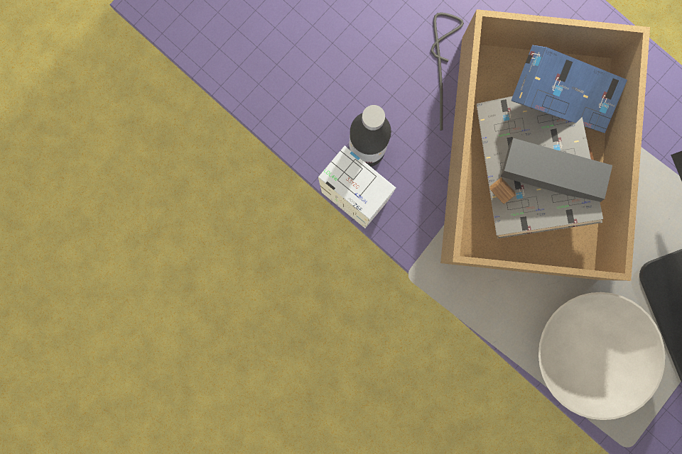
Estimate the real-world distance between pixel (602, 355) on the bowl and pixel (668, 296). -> A straight line from pixel (602, 355) on the bowl to pixel (668, 296) would be 14.4 cm long.
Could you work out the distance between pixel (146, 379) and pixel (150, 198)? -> The distance from pixel (146, 379) to pixel (150, 198) is 51.4 cm.
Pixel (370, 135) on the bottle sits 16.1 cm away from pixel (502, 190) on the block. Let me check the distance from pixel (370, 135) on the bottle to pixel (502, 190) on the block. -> From pixel (370, 135) on the bottle to pixel (502, 190) on the block it is 16.1 cm.
